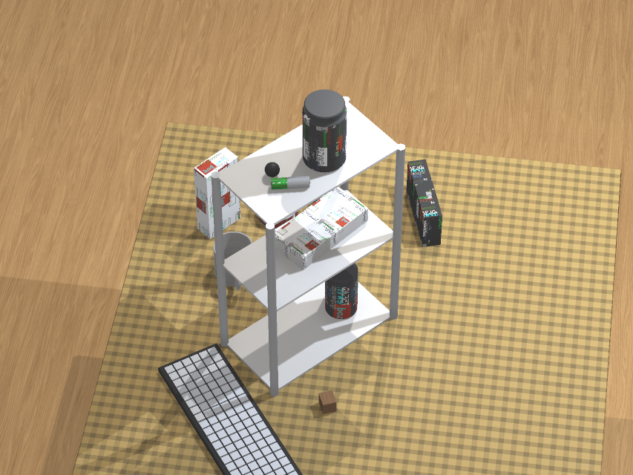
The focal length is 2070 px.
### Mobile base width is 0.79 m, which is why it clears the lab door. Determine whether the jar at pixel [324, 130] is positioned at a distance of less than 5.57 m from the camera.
Yes.

